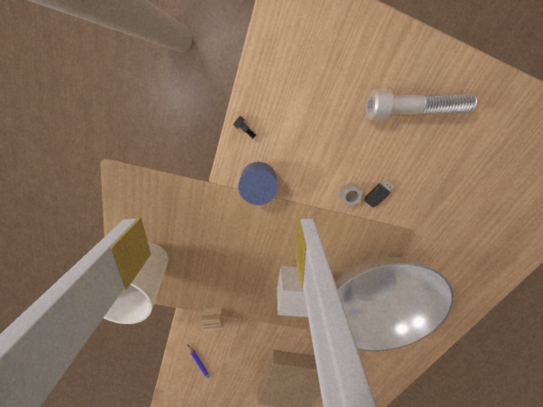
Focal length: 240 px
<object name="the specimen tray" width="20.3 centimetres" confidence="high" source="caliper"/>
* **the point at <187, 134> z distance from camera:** 105.4 centimetres
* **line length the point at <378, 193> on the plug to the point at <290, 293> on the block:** 18.5 centimetres
